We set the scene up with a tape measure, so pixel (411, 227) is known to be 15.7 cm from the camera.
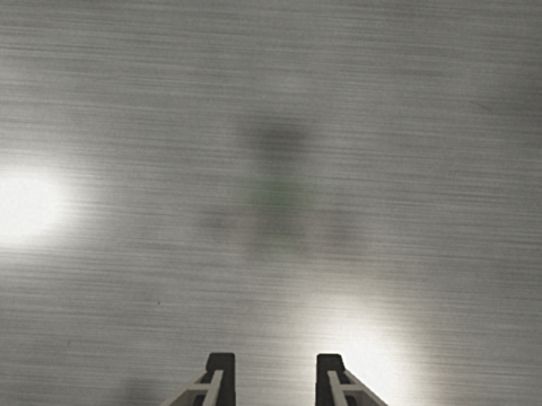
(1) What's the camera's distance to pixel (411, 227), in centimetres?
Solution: 15.7 cm
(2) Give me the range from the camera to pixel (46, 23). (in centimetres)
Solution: Around 14.7 cm
